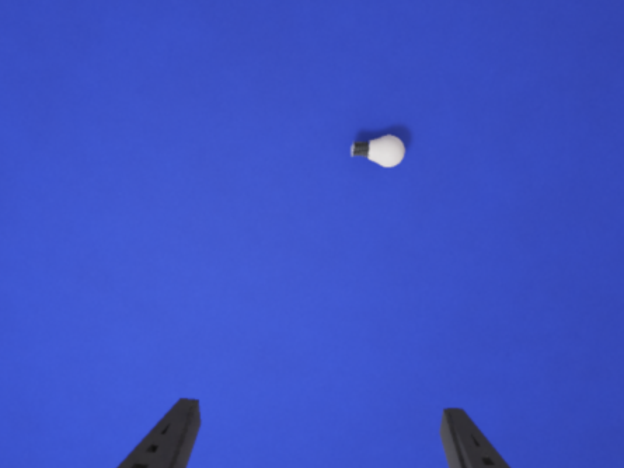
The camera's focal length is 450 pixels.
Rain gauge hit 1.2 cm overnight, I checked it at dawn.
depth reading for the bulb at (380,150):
35 cm
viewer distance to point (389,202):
38.8 cm
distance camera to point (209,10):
33.9 cm
